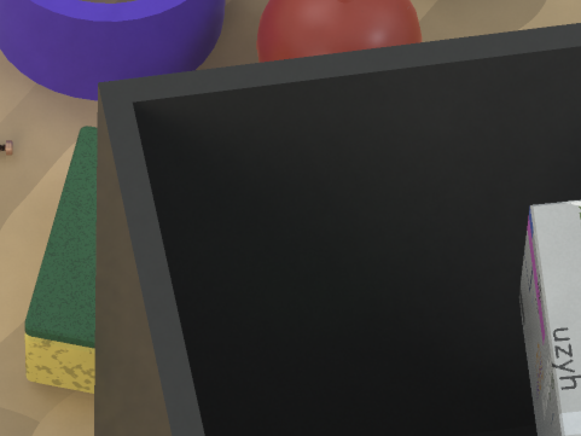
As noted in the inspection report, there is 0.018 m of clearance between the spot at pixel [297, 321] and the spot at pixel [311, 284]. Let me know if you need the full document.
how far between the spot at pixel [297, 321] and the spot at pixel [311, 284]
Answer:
0.018 m
